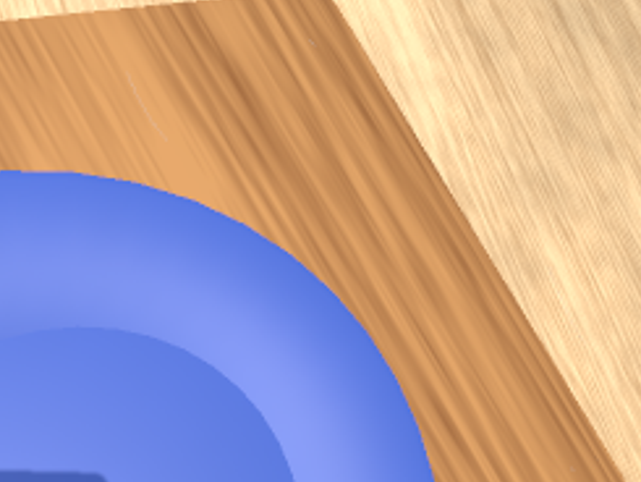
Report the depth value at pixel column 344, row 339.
about 22.2 cm
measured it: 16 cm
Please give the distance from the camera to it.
16 cm
